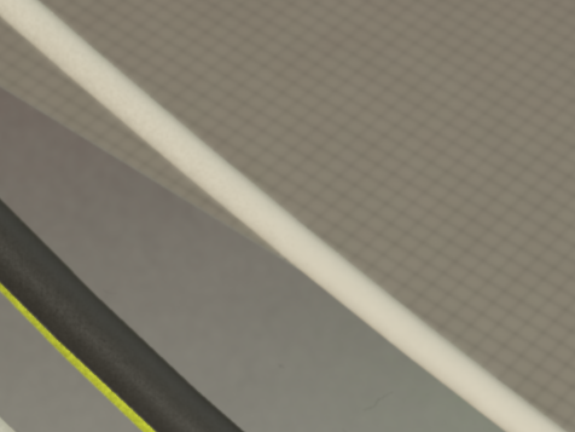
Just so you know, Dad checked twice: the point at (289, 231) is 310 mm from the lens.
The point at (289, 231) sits 310 mm from the camera.
